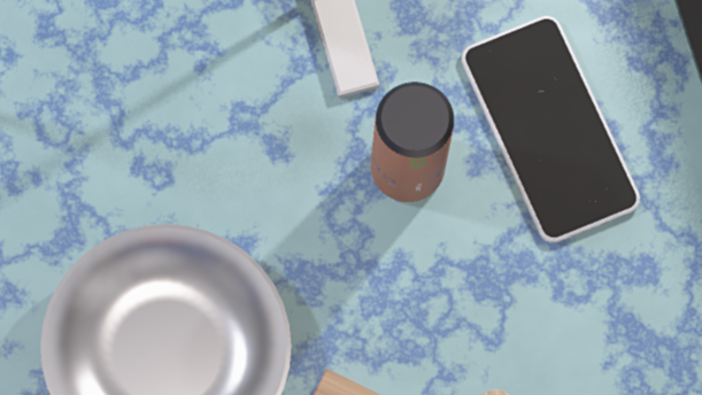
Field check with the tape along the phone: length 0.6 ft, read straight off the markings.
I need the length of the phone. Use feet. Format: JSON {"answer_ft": 0.6}
